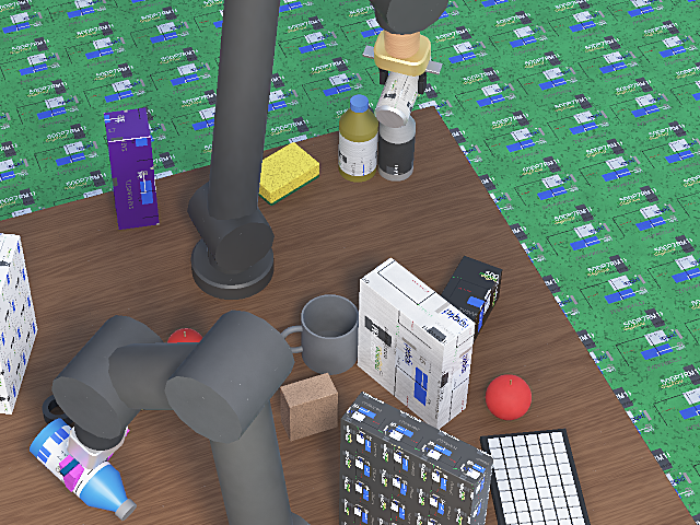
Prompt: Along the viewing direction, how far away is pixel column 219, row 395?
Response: 196 cm.

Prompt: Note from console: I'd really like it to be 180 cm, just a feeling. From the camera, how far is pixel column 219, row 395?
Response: 196 cm.

